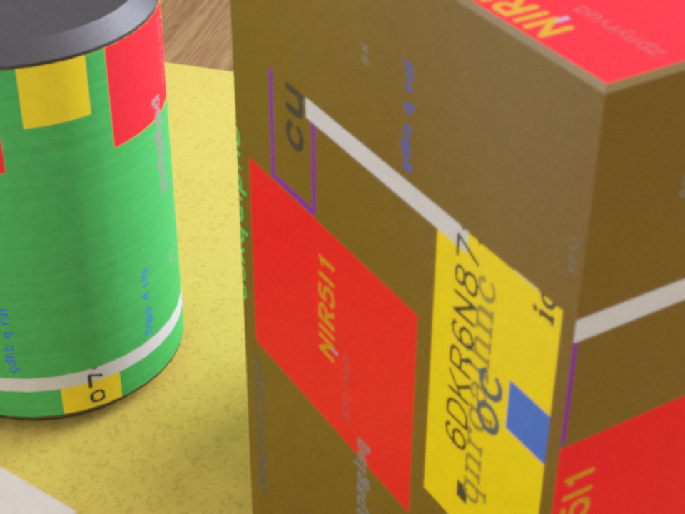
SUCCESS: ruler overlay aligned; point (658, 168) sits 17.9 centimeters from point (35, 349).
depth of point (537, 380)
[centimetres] 16.2
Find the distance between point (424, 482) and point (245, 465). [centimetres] 10.6
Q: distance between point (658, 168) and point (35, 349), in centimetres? 17.9
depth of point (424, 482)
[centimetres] 19.7
